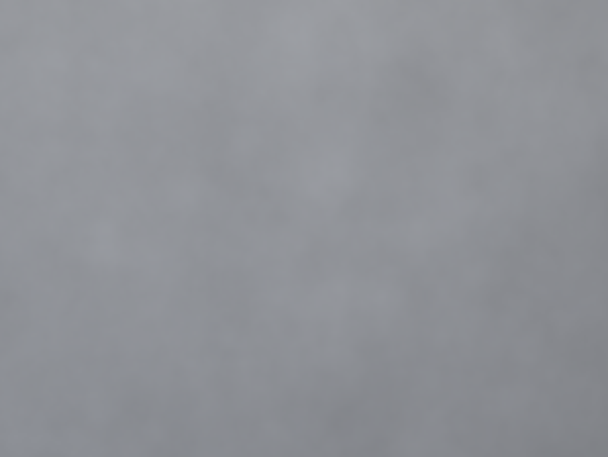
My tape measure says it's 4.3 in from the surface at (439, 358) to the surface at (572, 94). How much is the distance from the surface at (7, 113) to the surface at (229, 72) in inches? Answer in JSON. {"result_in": 2.9}
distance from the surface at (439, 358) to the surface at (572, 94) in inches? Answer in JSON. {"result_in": 4.3}
